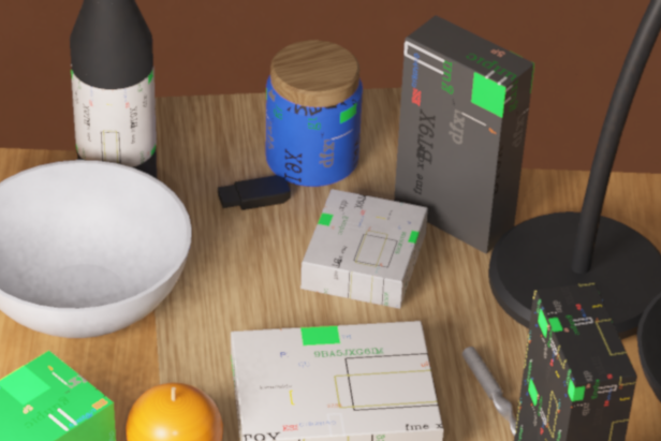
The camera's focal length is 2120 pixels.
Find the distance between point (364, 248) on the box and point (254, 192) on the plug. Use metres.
My estimate is 0.1m.
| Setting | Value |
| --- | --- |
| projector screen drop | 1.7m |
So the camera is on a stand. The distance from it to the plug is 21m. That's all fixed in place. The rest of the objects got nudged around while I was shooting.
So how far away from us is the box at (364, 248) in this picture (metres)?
1.6m.
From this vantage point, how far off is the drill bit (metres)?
I'd estimate 1.5m.
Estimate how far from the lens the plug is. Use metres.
That 21m doesn't fit this picture. I'd estimate 1.6m.
